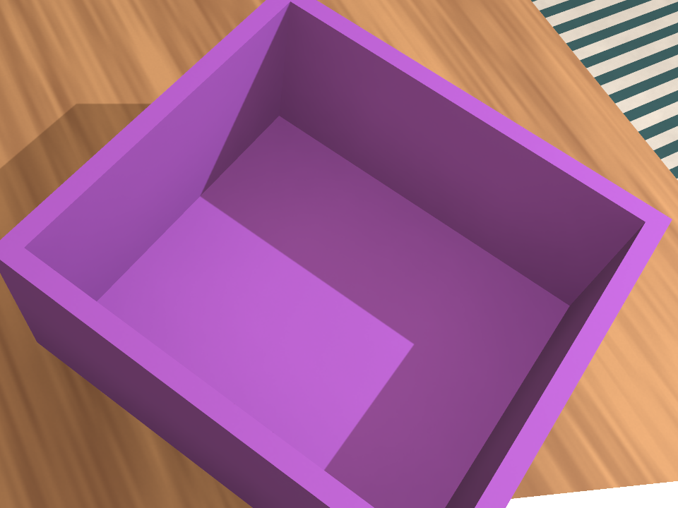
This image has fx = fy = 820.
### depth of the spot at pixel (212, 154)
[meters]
0.265 m

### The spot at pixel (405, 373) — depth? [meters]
0.256 m

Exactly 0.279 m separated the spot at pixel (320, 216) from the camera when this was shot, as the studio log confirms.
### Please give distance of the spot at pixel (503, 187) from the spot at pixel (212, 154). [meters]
0.093 m

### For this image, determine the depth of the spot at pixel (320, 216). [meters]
0.279 m

